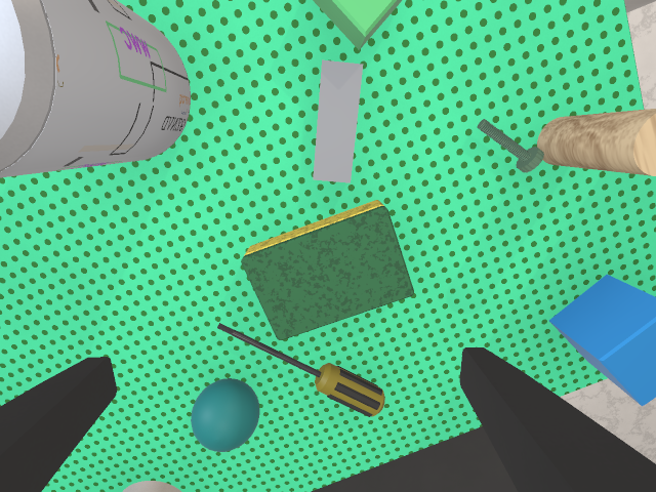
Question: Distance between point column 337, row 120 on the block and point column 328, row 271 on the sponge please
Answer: 81 mm.

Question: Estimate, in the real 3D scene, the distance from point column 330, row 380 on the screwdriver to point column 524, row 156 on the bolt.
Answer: 177 mm.

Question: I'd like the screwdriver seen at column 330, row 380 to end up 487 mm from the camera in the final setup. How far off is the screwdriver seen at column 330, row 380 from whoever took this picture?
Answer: 225 mm.

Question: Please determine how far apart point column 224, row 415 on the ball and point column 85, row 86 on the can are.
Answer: 181 mm.

